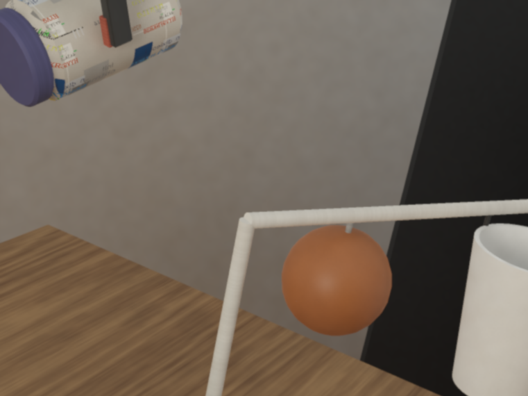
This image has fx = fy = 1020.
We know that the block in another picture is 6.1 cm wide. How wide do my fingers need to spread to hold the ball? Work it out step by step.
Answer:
Depth ≈ 60.1 cm
Endpoints: (282, 280), (391, 280)
Span in the image = 391 - 282 = 109 px
Real span = depth * span in the image / focal length = 60.1 * 109 / 1020 = 6.4 cm
